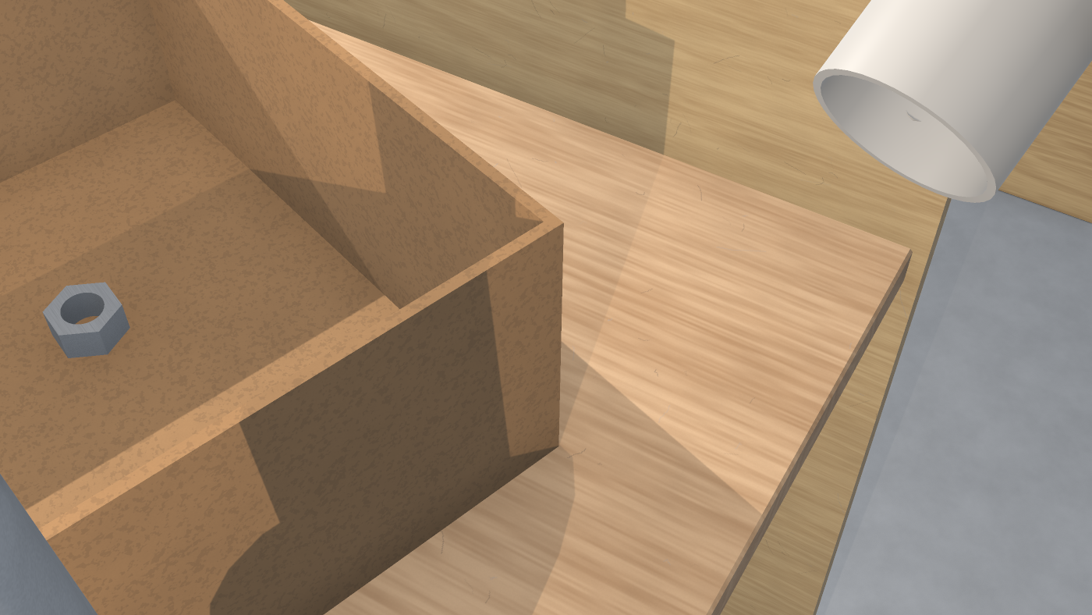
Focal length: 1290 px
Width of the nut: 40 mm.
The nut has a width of 40 mm.
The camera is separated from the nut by 753 mm.
